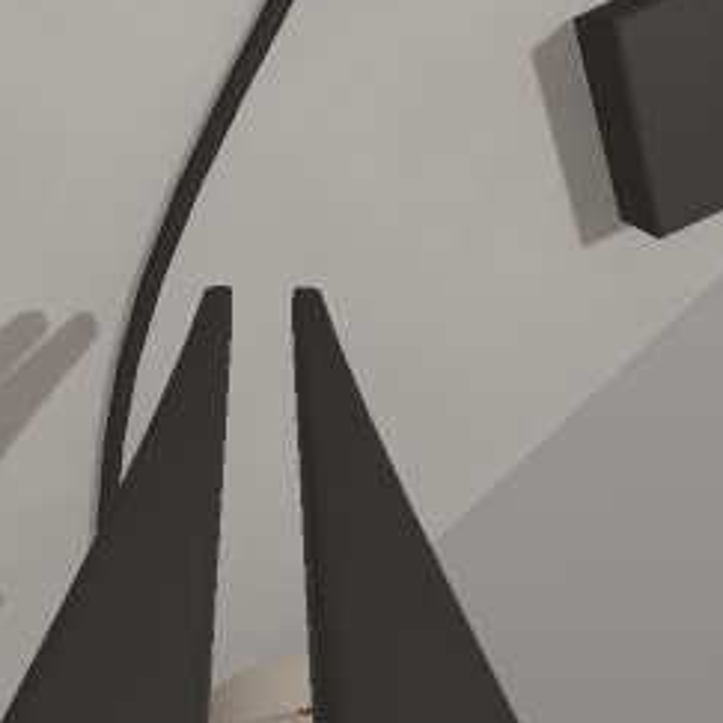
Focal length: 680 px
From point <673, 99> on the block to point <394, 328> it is 0.08 metres.
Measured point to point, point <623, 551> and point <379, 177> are 0.154 metres apart.
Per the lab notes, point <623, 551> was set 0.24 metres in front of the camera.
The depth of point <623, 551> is 0.24 metres.
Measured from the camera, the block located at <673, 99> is 0.144 metres away.
